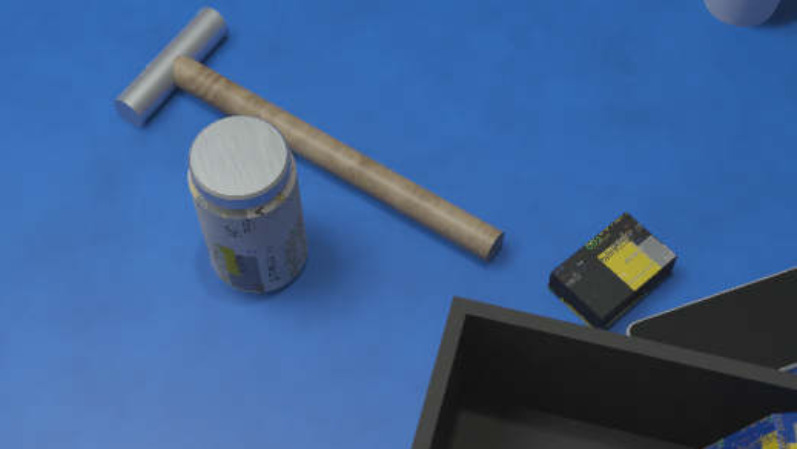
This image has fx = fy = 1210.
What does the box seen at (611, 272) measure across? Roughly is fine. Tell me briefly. Roughly 5 centimeters.
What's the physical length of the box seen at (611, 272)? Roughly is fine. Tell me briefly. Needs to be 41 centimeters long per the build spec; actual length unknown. Estimated 8 centimeters.
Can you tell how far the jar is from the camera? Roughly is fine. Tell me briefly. About 77 centimeters from the camera.
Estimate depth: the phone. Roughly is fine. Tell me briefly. That's 86 centimeters.
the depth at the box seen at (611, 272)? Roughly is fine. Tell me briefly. 86 centimeters, roughly.
